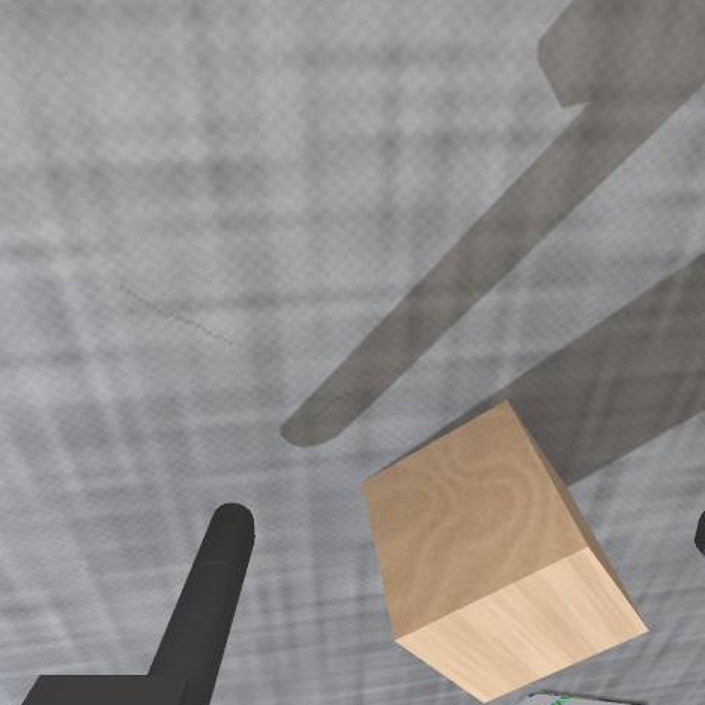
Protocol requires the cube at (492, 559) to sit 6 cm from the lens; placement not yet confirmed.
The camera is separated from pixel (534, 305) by 10 cm.
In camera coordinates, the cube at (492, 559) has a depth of 9 cm.
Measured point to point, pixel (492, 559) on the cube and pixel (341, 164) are 6 cm apart.
